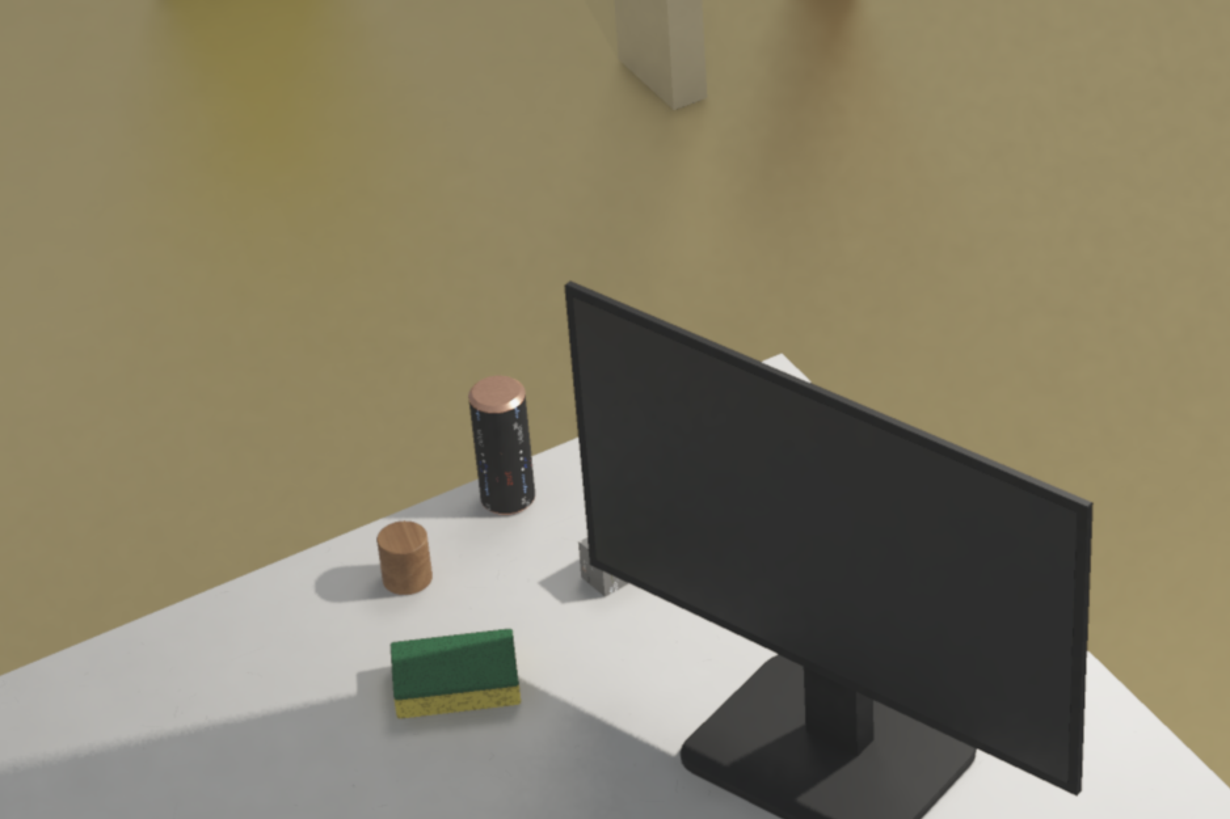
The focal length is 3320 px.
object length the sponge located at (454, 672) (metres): 0.11
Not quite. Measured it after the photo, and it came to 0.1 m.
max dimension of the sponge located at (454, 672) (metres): 0.1
